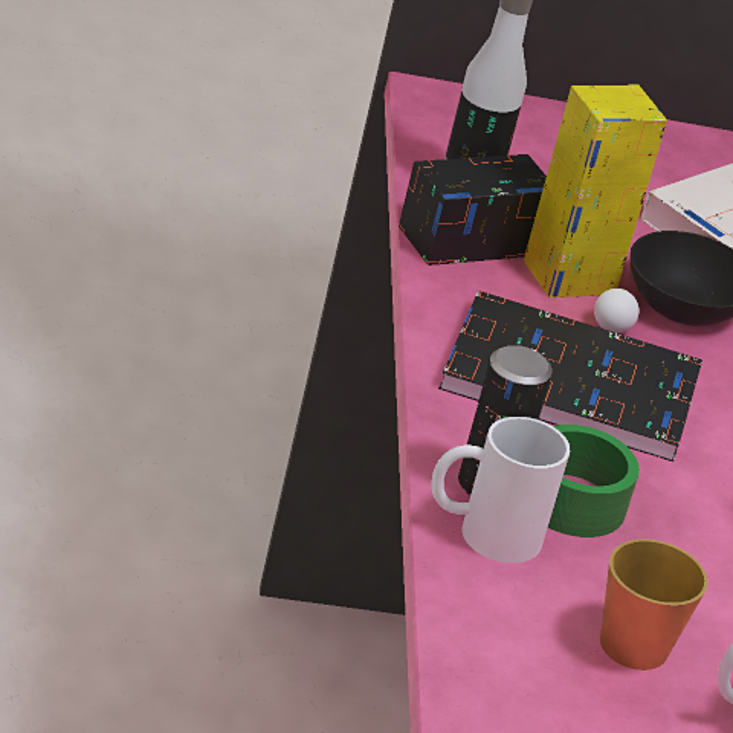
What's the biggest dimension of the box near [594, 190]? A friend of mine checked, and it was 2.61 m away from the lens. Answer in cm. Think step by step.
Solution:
Depth = 261.0 cm (given)
Edge pixels: (565, 296), (624, 86)
Size in pixels = √((624 - 565)² + (296 - 86)²) = 218 px
Focal length ≈ 2760 px
Real size = depth · size in pixels / focal length = 261.0 · 218 / 2760 = 20.6 cm
